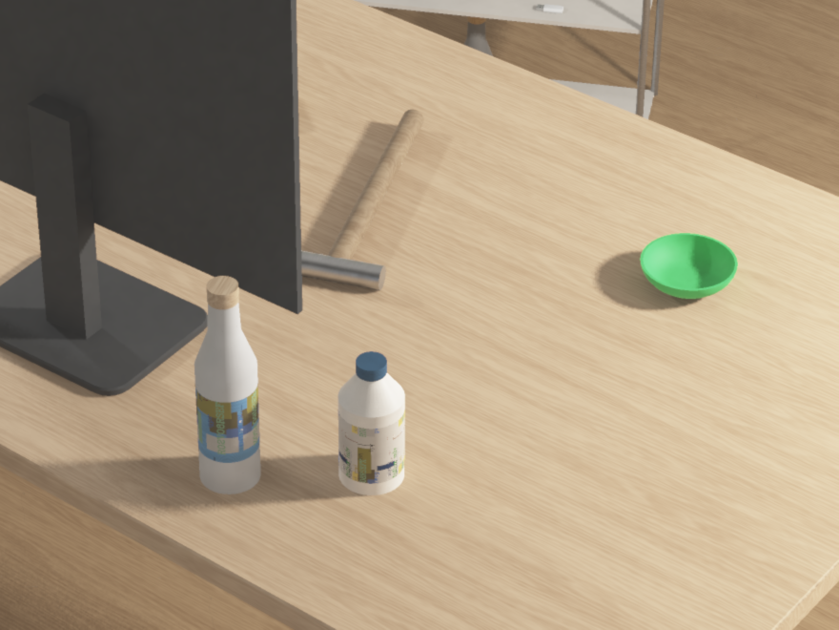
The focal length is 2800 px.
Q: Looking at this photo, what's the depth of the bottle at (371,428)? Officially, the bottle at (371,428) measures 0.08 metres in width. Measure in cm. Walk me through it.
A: Real span = 8.0 cm (as stated)
Endpoints: (338, 423), (404, 423)
Span in pixels = 404 - 338 = 66 px
Depth = focal length * real span / span in pixels = 2800 * 8.0 / 66 = 339.4 cm
